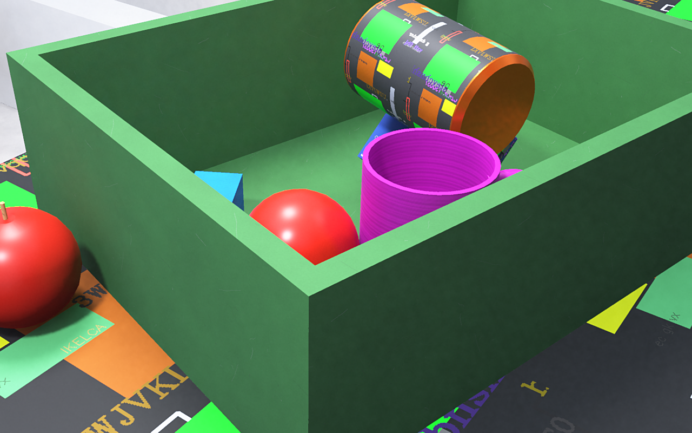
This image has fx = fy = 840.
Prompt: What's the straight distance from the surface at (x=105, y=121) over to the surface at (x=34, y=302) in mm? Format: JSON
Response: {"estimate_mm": 105}

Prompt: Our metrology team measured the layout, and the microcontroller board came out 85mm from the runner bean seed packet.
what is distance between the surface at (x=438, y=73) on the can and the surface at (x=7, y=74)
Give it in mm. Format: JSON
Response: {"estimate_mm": 1770}

